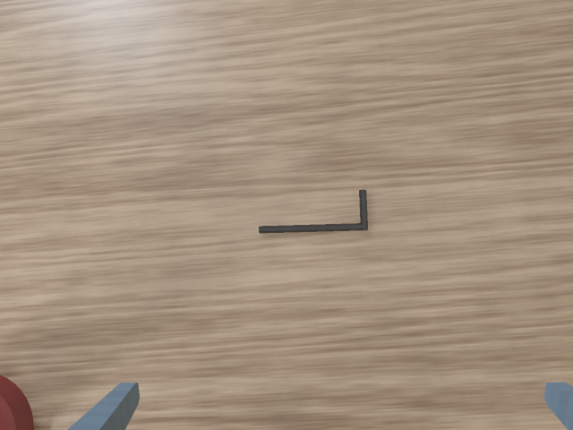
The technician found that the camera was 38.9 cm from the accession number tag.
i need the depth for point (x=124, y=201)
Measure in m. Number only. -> 0.301
